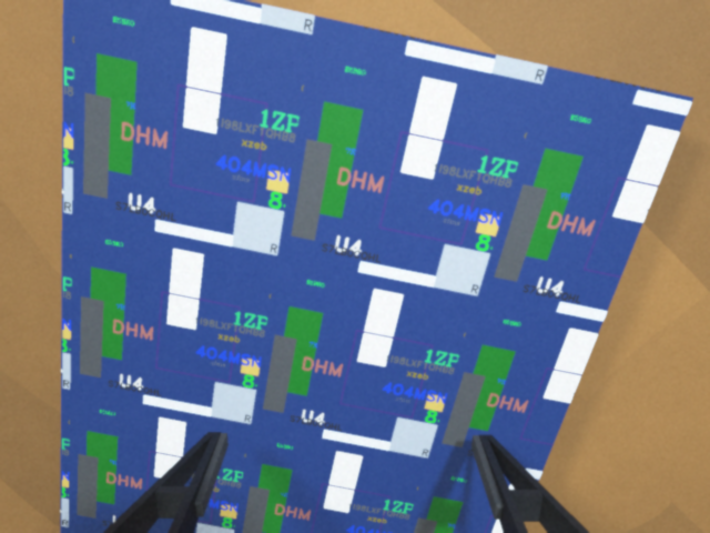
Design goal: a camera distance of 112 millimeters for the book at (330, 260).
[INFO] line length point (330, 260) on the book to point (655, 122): 82 millimeters.
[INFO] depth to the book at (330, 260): 131 millimeters.
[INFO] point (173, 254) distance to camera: 132 millimeters.
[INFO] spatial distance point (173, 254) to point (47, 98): 50 millimeters.
